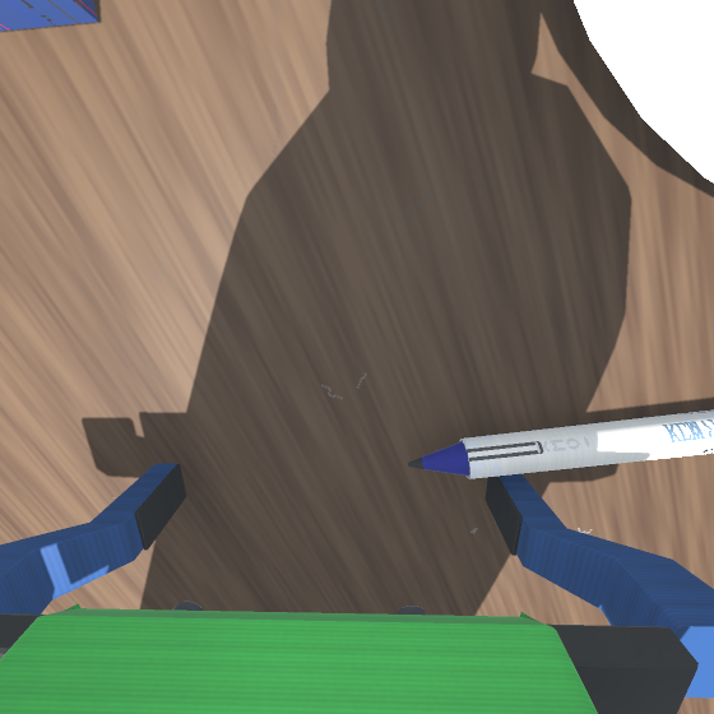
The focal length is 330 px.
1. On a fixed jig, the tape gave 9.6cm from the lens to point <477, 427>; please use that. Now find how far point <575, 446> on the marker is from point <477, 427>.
2.4cm
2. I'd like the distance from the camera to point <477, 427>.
9.6cm
